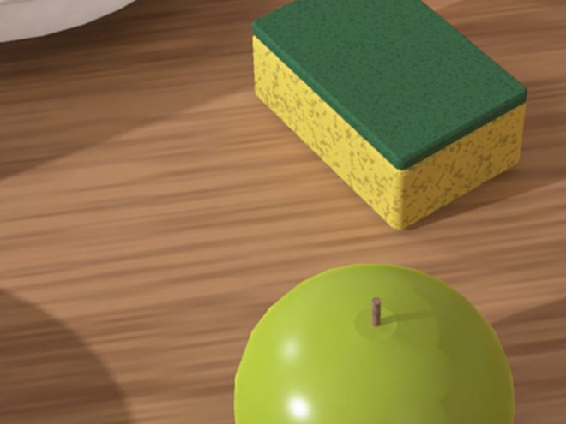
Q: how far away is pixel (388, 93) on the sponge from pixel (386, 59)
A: Looks like 1.7 centimeters.
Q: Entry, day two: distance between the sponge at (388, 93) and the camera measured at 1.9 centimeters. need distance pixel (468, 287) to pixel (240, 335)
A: Somewhere around 8 centimeters.
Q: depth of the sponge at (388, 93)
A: Roughly 56.8 centimeters. The 1.9 centimeters figure must have the wrong number or unit.
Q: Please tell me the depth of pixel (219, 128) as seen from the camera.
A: That's 61.1 centimeters.
